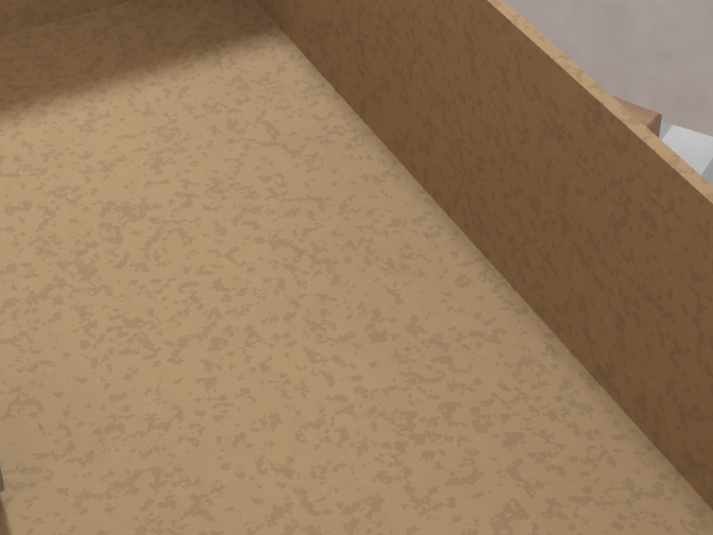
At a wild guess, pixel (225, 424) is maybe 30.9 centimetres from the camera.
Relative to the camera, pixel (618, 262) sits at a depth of 54.3 centimetres.
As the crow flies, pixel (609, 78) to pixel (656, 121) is 46.3 centimetres.
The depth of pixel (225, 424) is 57.3 centimetres.
